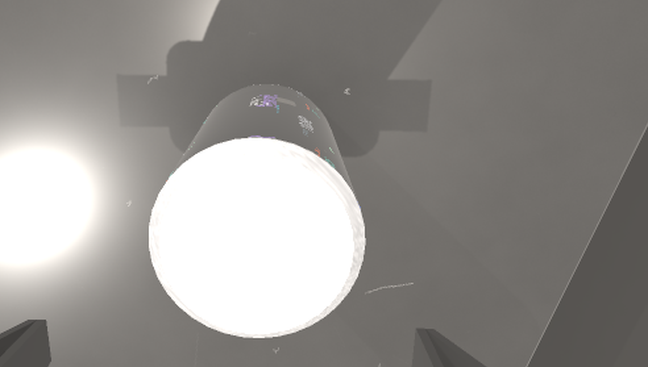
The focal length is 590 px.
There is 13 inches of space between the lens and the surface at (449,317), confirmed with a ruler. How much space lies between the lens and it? 13 inches
